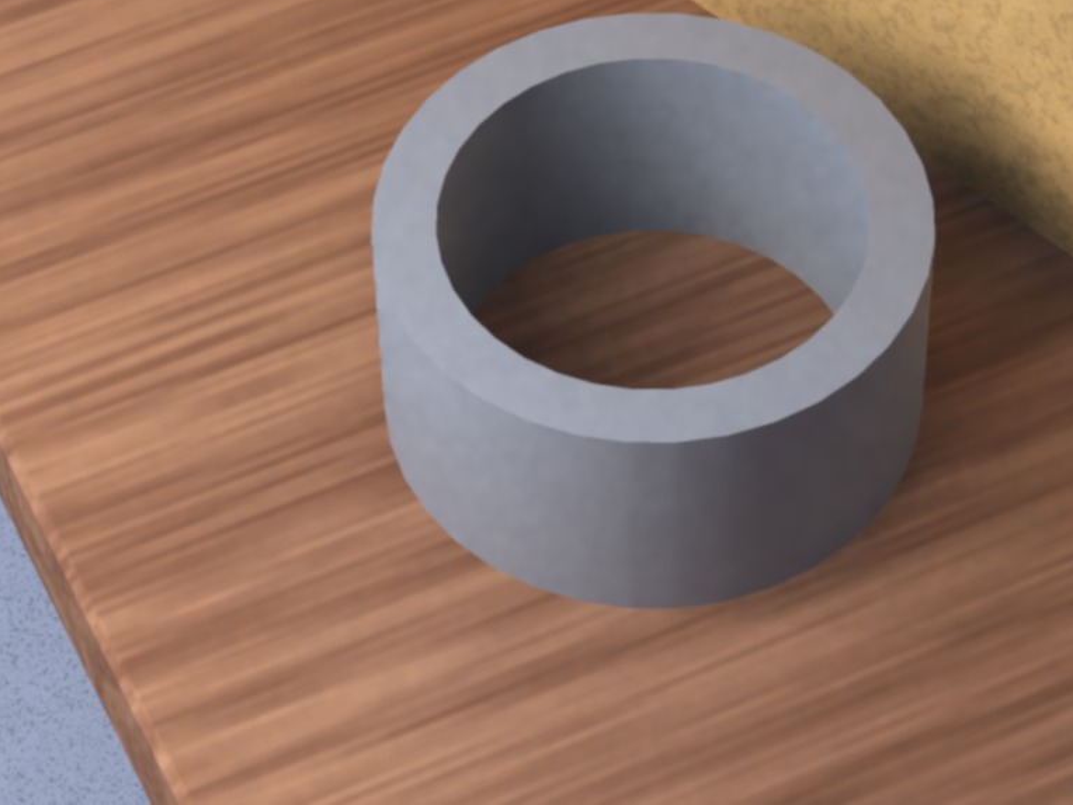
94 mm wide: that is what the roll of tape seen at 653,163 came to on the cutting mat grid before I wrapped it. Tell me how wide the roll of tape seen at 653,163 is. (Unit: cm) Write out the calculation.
True size ≈ 9.4 cm (given)
Answer: 9.4 cm
